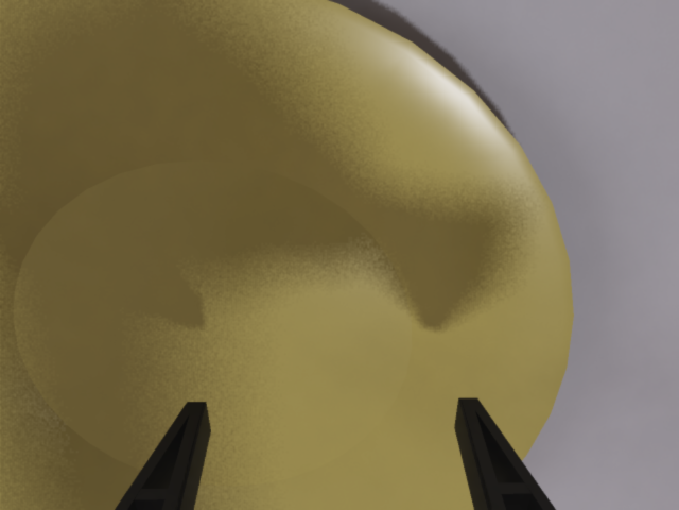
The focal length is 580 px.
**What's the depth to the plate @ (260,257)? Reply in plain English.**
It's 173 mm away.

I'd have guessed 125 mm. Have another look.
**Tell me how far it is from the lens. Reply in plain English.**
The camera is 173 mm from the plate @ (260,257).

